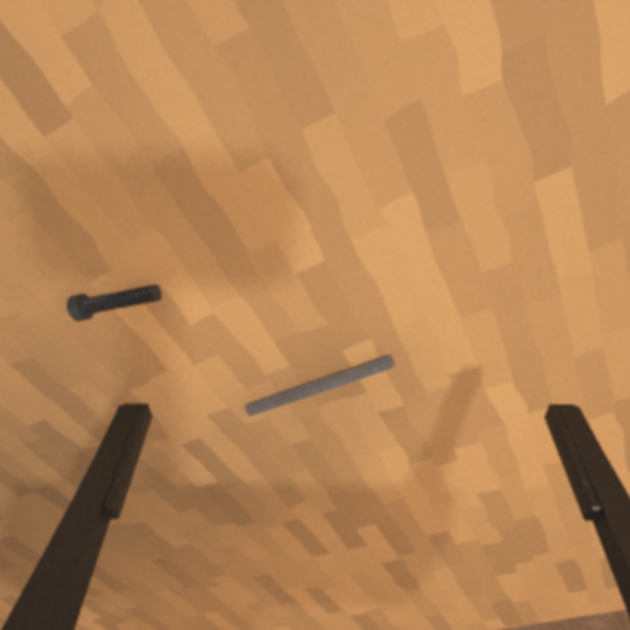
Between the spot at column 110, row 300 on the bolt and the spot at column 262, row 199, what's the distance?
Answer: 6.4 cm.
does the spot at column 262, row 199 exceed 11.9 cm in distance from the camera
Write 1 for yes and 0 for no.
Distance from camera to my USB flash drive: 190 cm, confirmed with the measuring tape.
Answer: 1.
